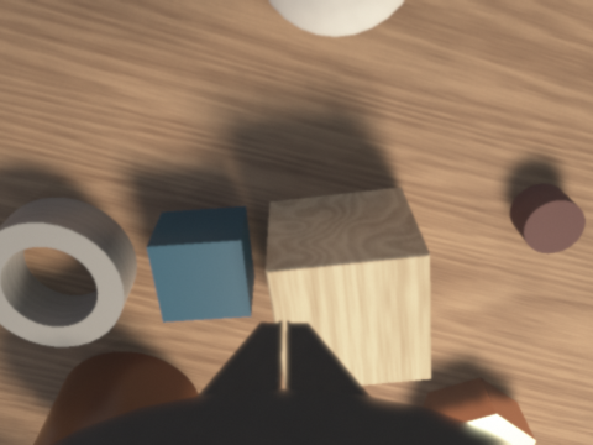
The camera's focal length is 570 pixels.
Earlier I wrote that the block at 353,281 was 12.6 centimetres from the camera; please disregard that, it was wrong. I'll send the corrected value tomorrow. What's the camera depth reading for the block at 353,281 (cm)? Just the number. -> 16
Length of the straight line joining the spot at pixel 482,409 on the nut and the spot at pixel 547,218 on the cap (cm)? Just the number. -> 8.2
